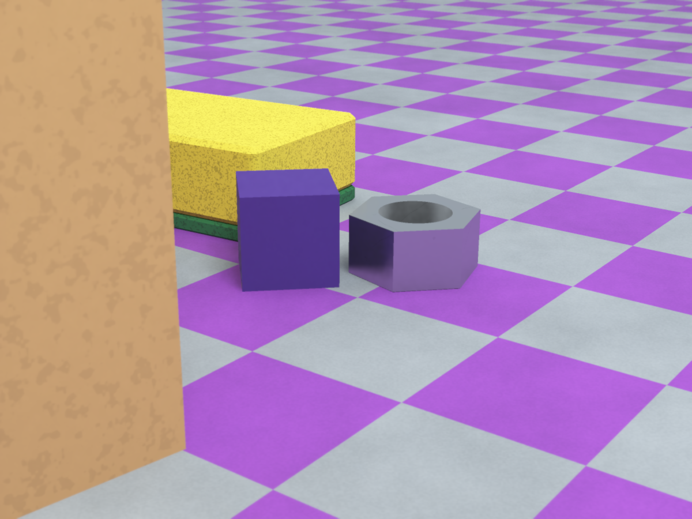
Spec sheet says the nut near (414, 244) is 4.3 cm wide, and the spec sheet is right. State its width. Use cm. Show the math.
Actual size = 4.3 cm (given)
There's nothing to calculate: the width is 4.3 cm.
